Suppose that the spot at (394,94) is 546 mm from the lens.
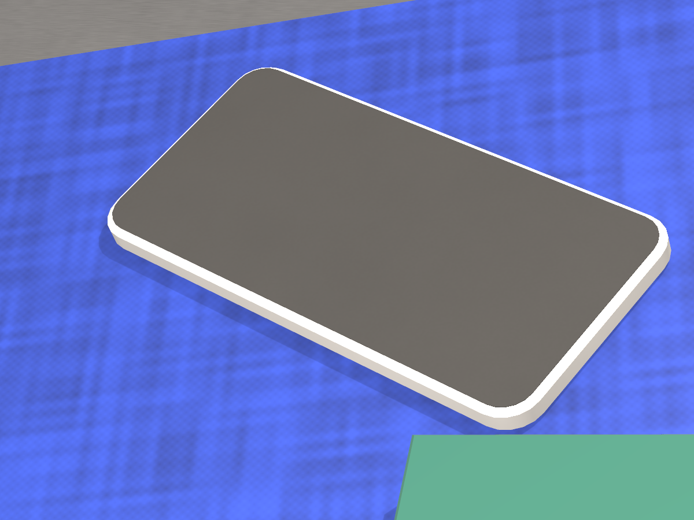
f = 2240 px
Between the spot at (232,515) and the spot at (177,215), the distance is 86 mm.
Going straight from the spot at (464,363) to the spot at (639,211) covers 54 mm.
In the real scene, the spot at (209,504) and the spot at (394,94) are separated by 123 mm, point to point.
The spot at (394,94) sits 546 mm from the camera.
